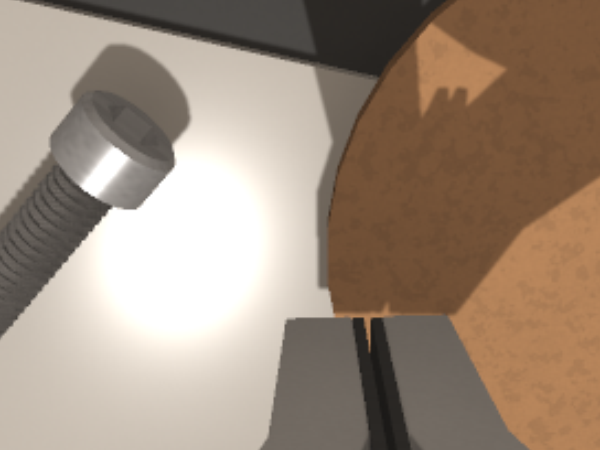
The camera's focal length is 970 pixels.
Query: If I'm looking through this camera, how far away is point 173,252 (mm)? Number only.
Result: 147
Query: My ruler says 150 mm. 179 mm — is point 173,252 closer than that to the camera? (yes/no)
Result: Yes
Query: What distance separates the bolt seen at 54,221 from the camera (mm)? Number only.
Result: 135
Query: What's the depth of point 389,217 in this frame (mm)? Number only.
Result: 142
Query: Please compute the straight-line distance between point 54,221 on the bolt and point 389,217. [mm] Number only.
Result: 48
